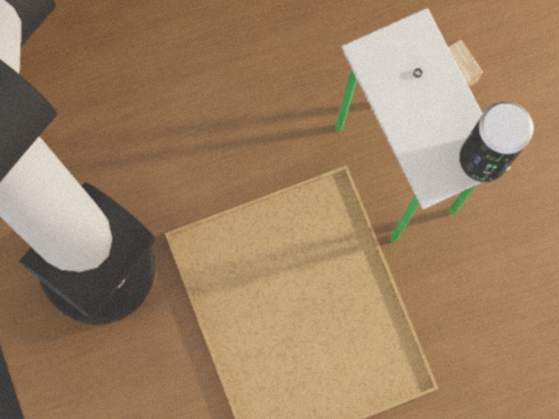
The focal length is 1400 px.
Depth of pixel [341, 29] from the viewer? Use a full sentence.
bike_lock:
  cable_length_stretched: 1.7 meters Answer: Pixel [341, 29] is at a depth of 1.82 meters.
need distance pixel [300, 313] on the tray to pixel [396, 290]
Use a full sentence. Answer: The straight-line distance between pixel [300, 313] on the tray and pixel [396, 290] is 0.12 meters.
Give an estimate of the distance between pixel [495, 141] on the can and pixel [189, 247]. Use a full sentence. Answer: In the real scene, pixel [495, 141] on the can and pixel [189, 247] are separated by 0.52 meters, point to point.
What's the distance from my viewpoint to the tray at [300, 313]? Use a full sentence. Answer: Measured from the camera, the tray at [300, 313] is 1.74 meters away.
